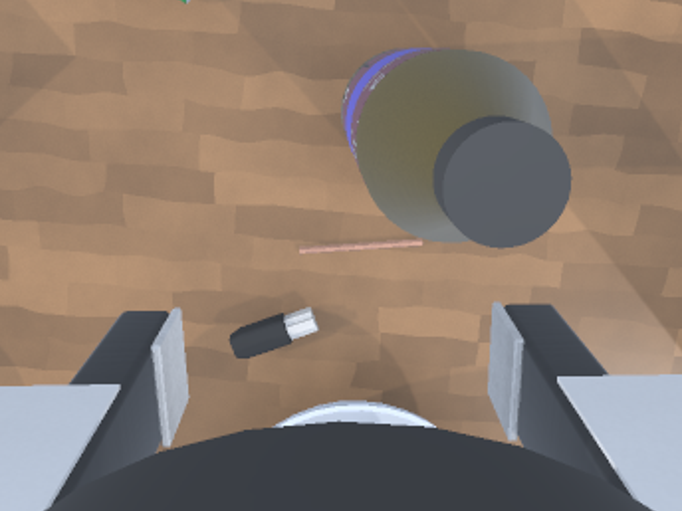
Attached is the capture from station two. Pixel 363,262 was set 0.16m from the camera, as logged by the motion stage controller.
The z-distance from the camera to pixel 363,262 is 0.16m.
